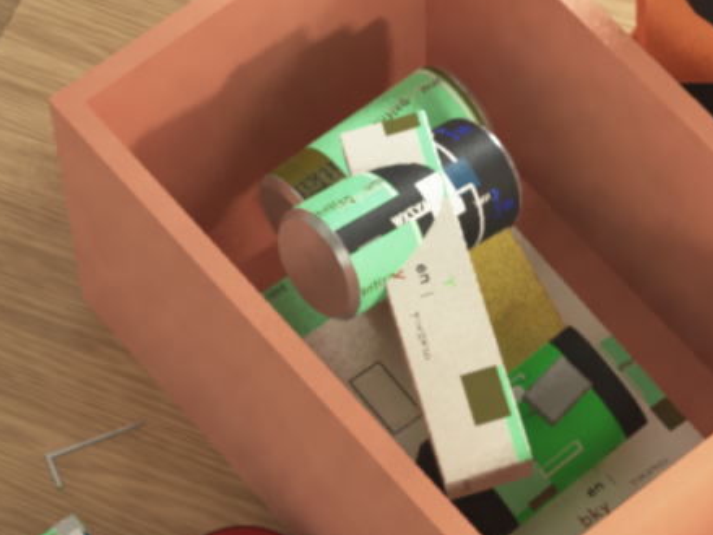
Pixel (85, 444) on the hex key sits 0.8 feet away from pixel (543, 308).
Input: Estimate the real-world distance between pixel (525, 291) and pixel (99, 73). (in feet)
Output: 0.8 feet
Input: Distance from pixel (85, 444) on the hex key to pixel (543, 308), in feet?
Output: 0.8 feet
